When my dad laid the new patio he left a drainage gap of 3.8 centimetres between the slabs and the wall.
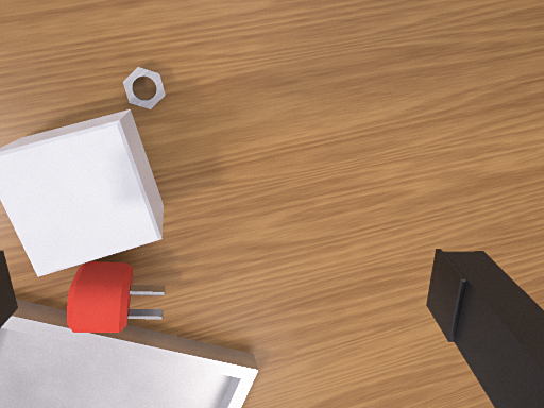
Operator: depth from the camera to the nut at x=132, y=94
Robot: 18.8 centimetres.
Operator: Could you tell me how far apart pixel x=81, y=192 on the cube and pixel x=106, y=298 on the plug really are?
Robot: 5.3 centimetres.
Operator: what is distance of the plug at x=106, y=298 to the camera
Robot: 18.5 centimetres.
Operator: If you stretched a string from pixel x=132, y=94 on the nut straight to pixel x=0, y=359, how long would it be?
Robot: 15 centimetres.
